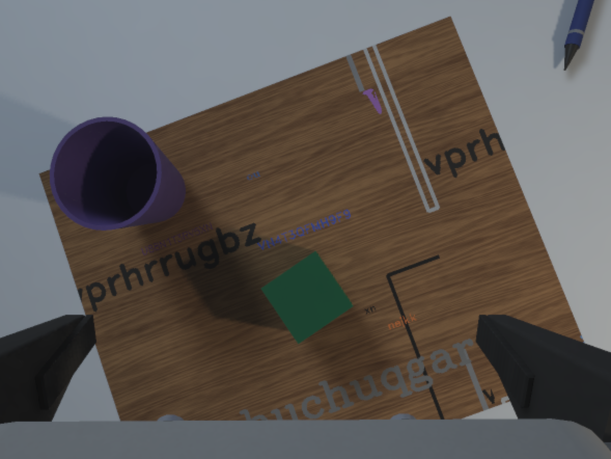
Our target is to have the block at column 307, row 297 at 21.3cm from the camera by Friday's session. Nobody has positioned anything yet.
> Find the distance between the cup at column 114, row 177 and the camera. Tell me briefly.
Depth: 38cm.
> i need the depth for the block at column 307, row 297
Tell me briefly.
The block at column 307, row 297 sits about 34.6cm away.
